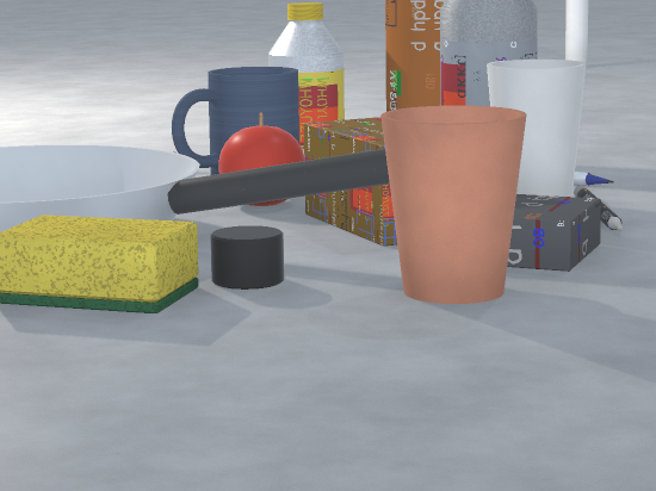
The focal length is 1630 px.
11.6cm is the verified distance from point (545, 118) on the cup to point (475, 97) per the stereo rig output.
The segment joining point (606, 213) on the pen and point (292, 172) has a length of 31.8cm.
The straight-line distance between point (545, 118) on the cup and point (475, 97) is 11.6cm.
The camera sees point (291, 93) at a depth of 174.7cm.
